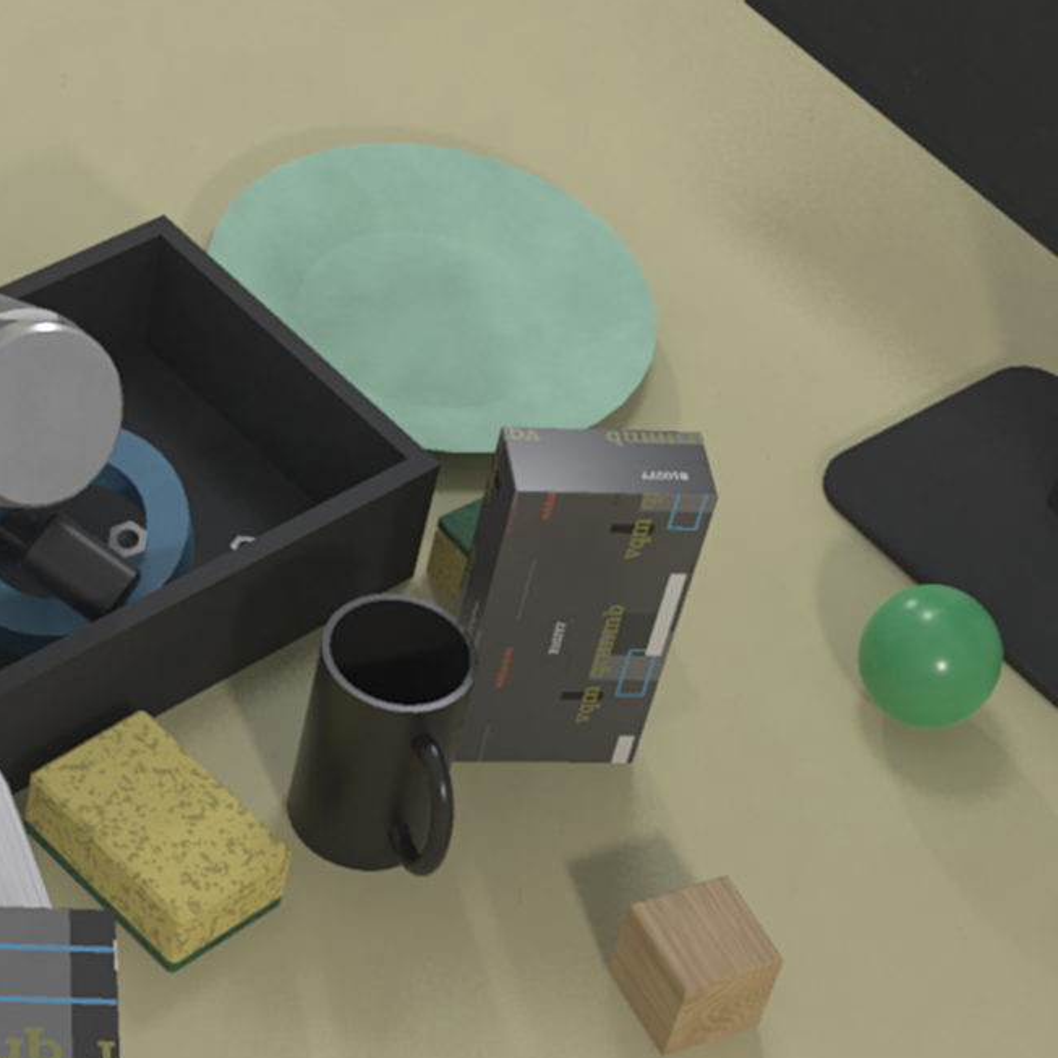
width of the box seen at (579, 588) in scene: 0.09 m.
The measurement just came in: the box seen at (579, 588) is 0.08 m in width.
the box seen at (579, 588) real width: 0.08 m.
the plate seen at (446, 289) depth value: 1.51 m.
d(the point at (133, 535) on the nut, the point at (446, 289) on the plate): 0.25 m.
